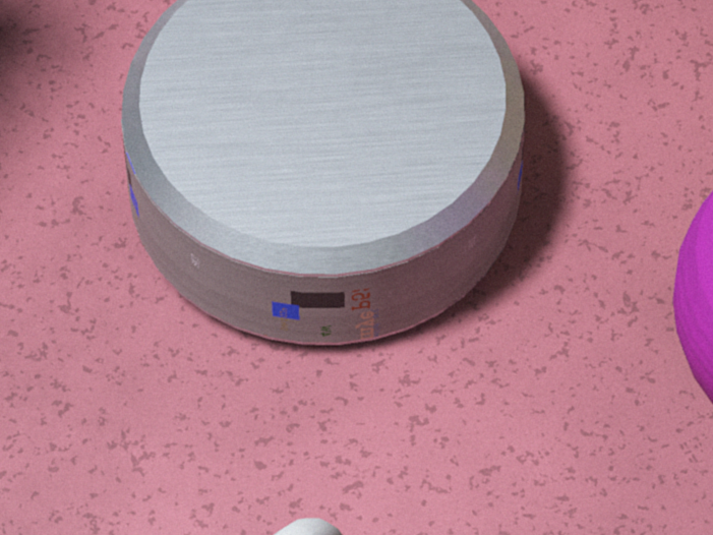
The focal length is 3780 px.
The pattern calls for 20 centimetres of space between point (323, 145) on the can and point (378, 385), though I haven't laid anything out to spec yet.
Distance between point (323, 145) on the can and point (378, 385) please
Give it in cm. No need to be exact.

5

